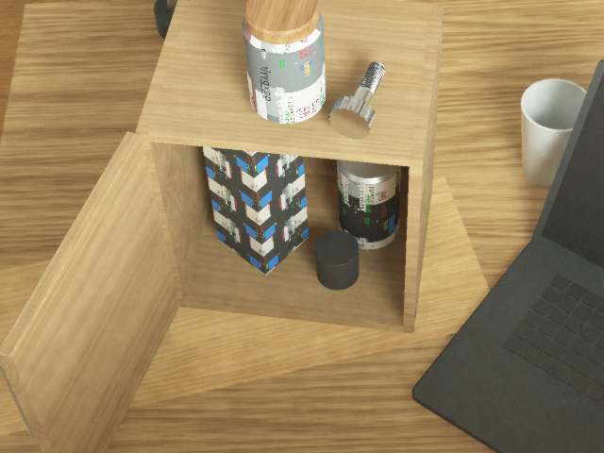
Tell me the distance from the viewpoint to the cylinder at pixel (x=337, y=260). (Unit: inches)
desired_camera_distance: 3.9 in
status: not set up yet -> 50.9 in
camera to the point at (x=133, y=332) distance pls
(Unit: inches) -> 48 in
